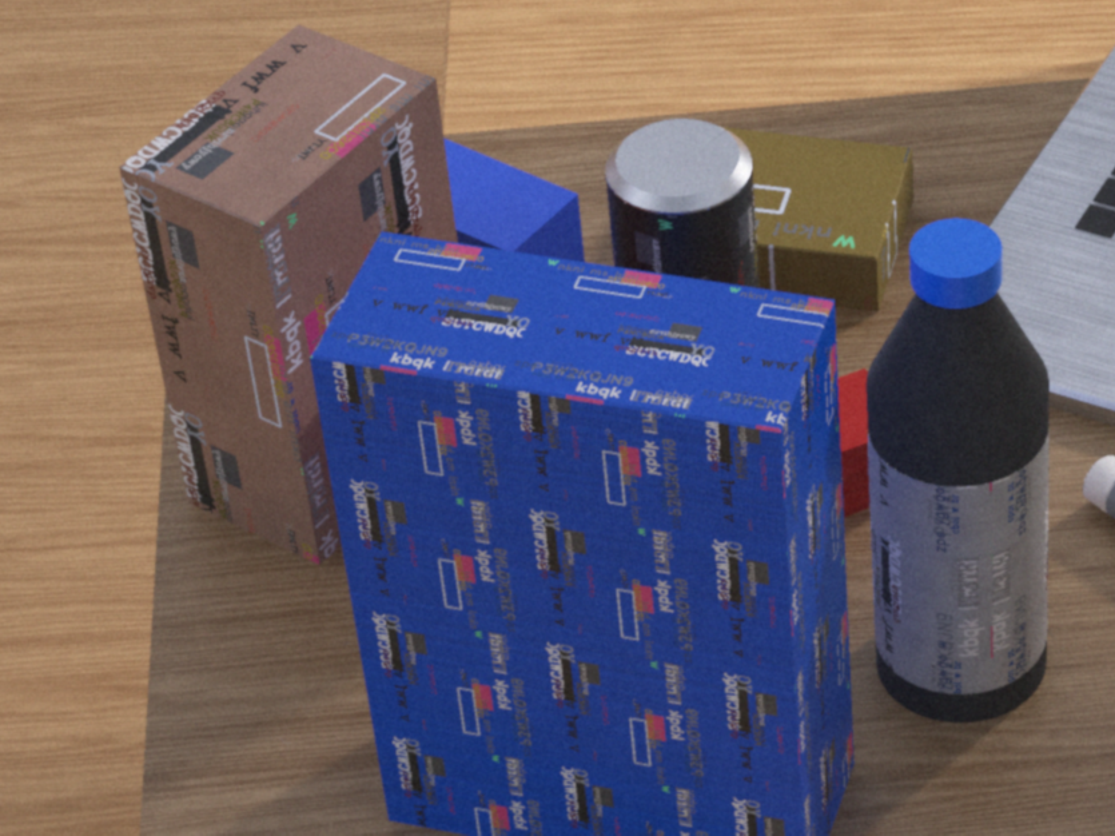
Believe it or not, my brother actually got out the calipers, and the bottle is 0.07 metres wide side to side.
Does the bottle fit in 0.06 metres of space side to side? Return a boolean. False
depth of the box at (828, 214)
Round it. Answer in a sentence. The box at (828, 214) has a depth from the camera of 1.69 metres.
